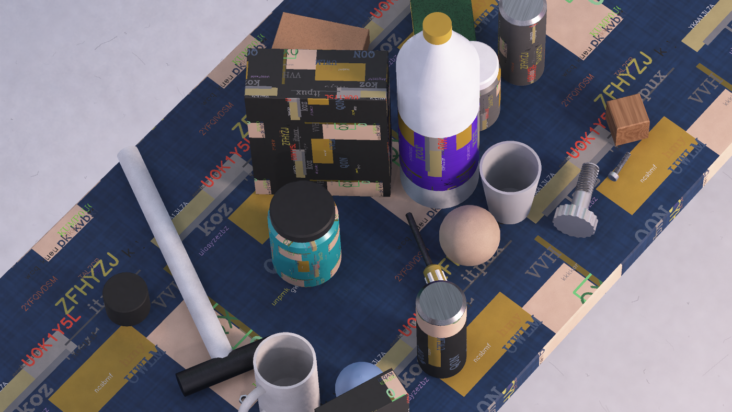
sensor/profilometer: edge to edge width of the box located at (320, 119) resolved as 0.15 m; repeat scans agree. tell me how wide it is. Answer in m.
0.15 m
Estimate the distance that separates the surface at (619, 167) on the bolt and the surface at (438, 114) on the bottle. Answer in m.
0.28 m
